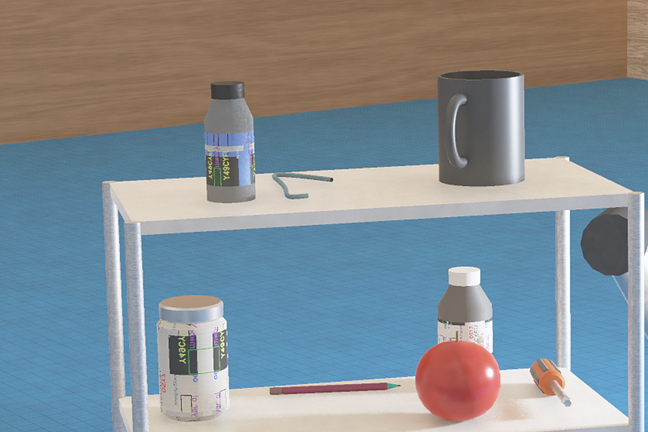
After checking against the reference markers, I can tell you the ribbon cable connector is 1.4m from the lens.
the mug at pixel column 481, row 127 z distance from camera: 1.95m
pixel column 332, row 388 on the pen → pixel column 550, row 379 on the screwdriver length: 0.21m
